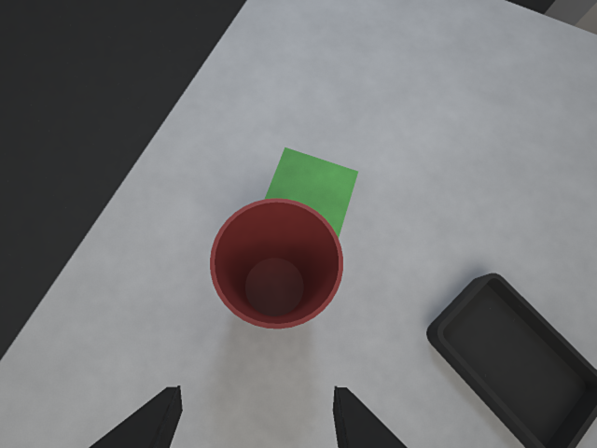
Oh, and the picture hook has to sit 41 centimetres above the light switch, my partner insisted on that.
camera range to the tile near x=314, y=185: 36 centimetres
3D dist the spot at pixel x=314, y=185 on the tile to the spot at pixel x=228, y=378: 20 centimetres
